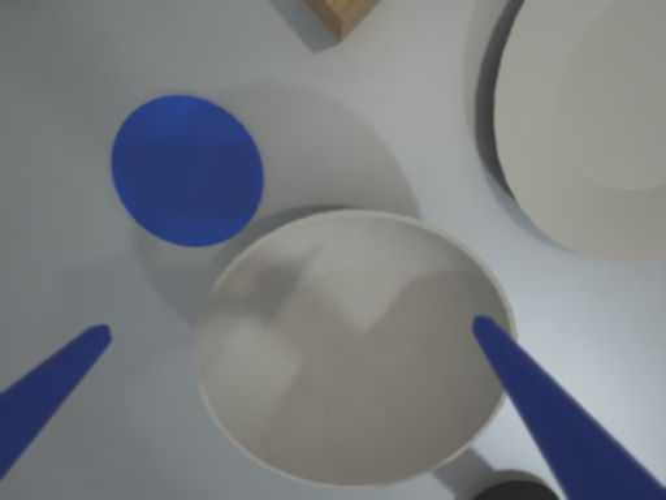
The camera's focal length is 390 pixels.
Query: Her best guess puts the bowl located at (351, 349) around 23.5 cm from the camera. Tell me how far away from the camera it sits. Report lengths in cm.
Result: approximately 28.6 cm
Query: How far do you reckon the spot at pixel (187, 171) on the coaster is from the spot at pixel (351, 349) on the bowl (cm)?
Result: approximately 16.7 cm
